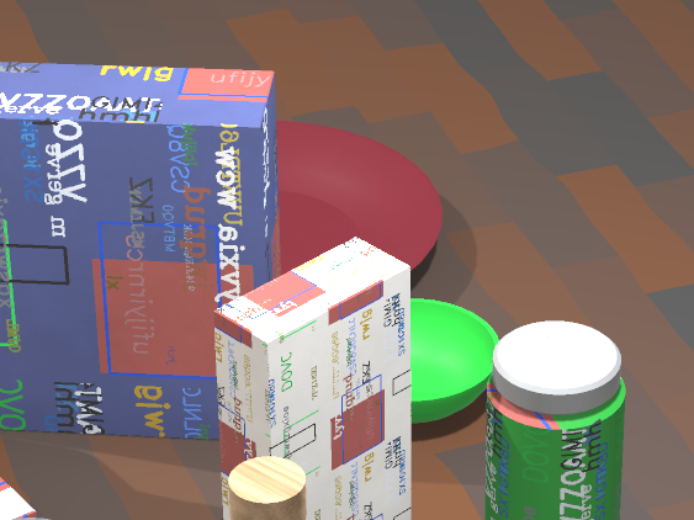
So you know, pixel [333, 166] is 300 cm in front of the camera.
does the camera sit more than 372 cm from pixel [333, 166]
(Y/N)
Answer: N.
